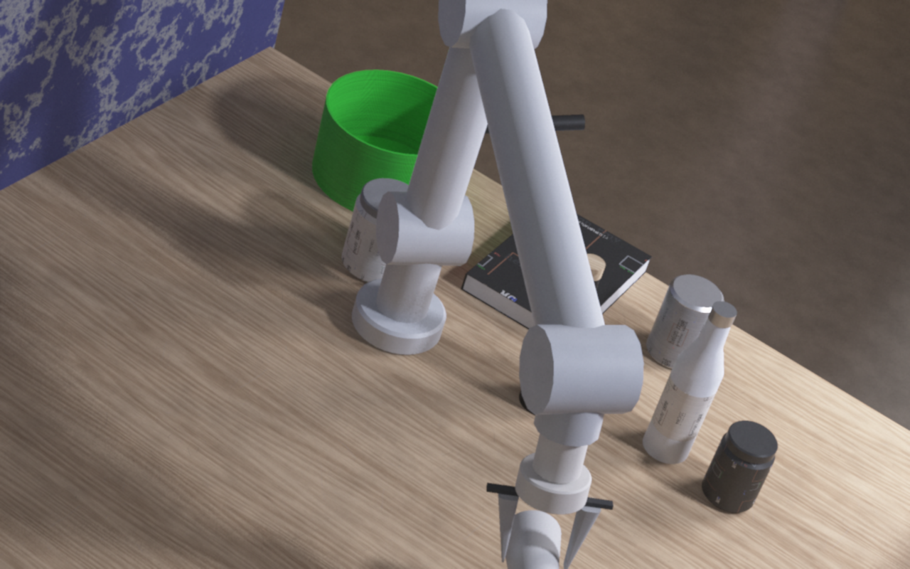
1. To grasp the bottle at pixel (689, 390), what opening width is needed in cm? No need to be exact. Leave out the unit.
6
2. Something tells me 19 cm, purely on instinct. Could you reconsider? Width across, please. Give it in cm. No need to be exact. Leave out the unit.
6
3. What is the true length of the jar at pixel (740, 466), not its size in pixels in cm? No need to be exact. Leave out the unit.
11
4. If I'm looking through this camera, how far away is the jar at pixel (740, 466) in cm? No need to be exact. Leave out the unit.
234
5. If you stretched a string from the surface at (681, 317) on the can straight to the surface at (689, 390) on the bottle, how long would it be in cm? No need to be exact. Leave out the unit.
19
